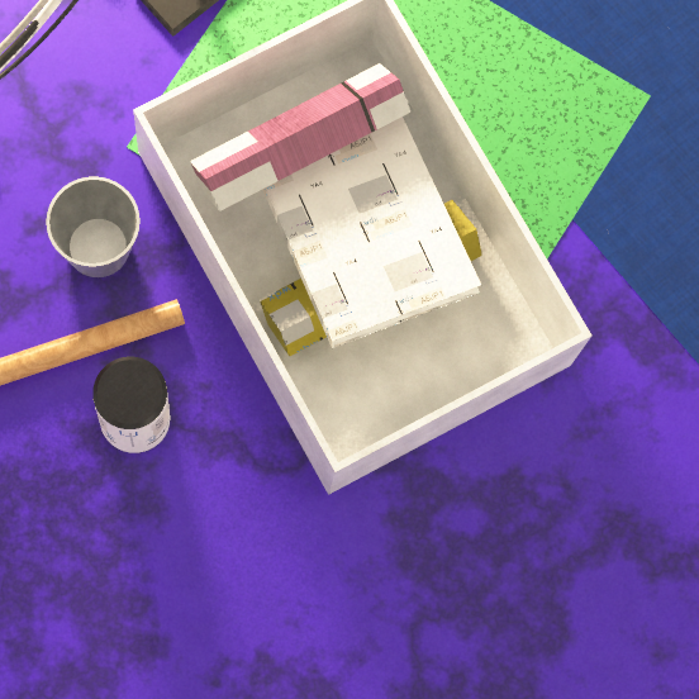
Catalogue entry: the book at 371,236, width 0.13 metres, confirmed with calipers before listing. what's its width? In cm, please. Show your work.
True span = 13.0 cm (given)
Answer: 13.0 cm
